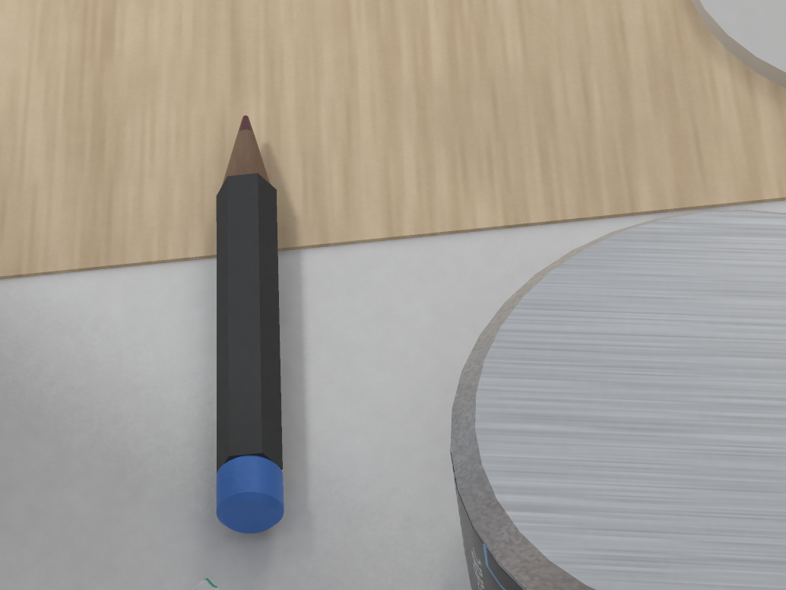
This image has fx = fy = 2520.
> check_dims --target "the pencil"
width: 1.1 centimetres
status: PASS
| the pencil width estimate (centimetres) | 1.1 |
